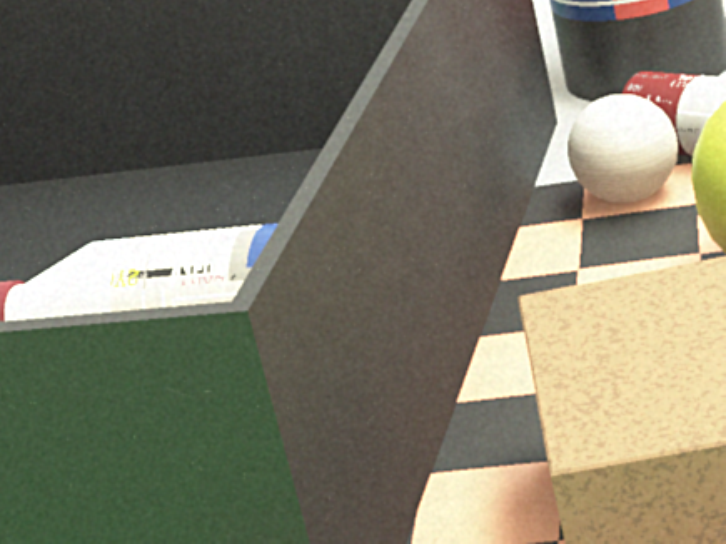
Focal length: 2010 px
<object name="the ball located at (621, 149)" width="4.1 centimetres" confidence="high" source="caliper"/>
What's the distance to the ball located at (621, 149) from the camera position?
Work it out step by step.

True span ≈ 4.1 cm (from the question)
Edges: (568, 149), (676, 149)
Span in pixels = 676 - 568 = 108 px
Depth = focal length · true span / span in pixels = 2010 · 4.1 / 108 = 76.3 cm
